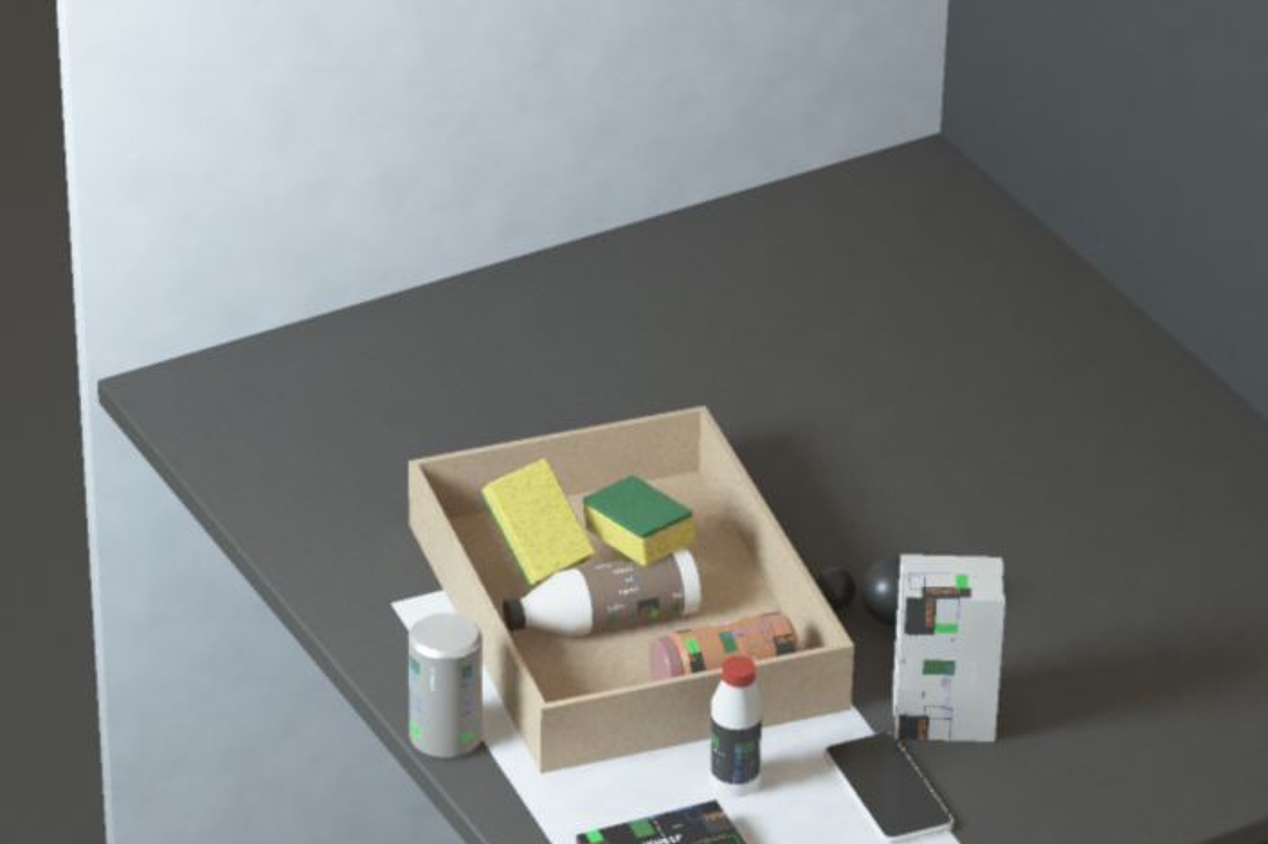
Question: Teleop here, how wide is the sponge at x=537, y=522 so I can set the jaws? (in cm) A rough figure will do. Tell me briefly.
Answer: 7 cm or so.

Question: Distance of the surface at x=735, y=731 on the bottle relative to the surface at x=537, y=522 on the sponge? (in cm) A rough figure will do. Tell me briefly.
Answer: About 34 cm.

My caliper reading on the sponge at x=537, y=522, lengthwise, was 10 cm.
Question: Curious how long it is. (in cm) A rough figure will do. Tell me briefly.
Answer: Using the given value, 10 cm.

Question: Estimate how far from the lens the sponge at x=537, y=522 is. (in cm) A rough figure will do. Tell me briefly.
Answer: Depth: 462 cm.

